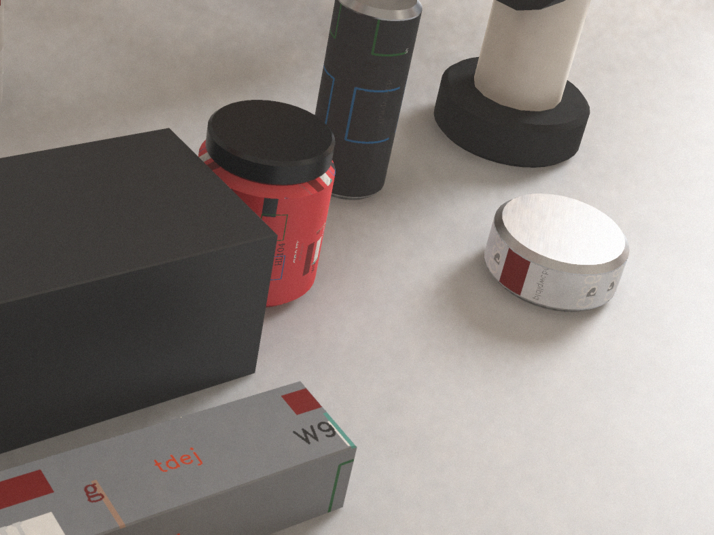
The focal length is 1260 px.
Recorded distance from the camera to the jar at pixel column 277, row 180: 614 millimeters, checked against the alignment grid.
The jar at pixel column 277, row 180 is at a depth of 614 millimeters.
